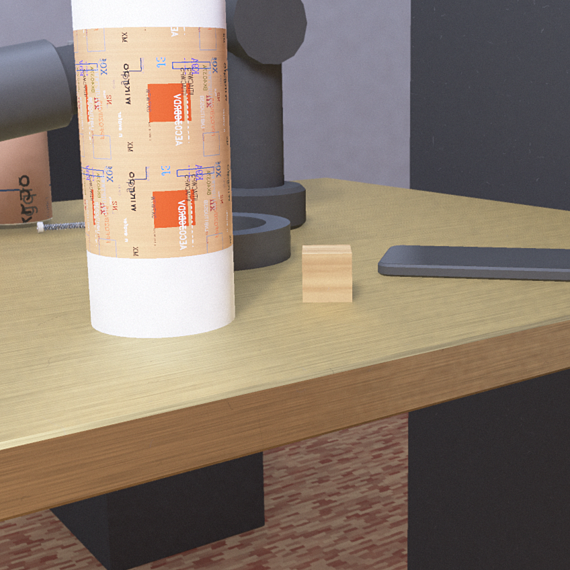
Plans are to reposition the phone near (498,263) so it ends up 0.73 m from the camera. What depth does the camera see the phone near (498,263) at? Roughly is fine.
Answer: 0.6 m
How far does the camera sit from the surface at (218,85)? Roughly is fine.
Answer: 0.47 m
